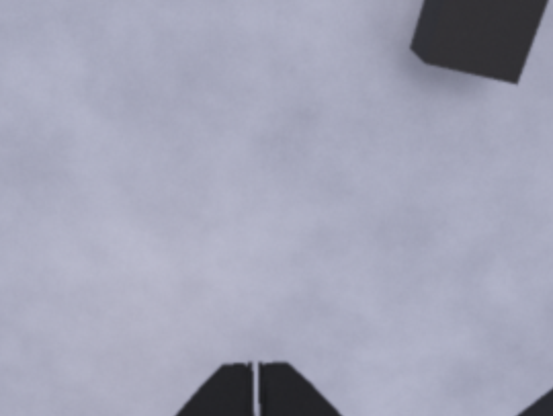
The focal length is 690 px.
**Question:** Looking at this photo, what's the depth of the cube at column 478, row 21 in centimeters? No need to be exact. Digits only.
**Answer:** 24

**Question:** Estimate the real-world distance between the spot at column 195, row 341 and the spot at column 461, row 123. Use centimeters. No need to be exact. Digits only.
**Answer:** 16

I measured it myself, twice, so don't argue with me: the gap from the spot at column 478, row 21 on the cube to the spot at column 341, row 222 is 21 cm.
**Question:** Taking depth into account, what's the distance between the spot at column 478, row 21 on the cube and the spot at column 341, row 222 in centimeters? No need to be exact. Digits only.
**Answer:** 21

